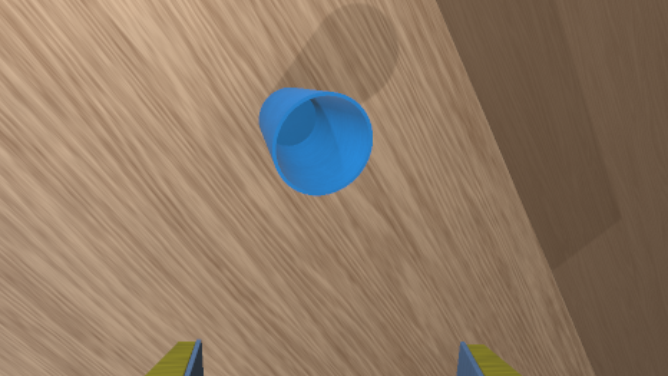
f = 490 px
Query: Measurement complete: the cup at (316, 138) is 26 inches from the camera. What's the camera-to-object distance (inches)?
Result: 26 inches
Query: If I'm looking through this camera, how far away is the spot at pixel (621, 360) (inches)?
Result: approximately 111.5 inches
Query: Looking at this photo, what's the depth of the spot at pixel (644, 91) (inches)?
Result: approximately 85.5 inches
